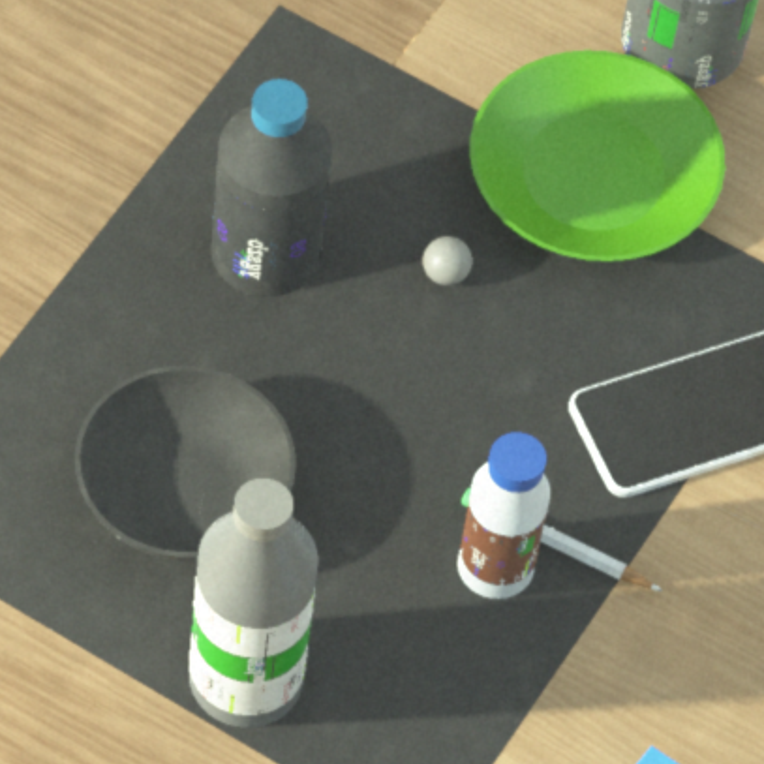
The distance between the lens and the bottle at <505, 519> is 2.3 metres.
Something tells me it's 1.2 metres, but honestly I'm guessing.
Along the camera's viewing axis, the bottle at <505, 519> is 2.3 metres out.
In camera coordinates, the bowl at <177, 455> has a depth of 2.4 metres.
